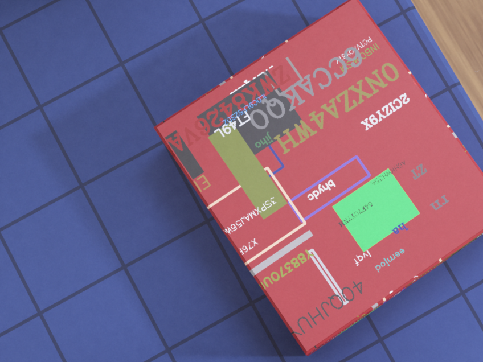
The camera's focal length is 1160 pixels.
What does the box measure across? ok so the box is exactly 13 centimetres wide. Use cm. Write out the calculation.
Actual span ≈ 13.0 cm (your figure)
So the width is 13.0 cm.
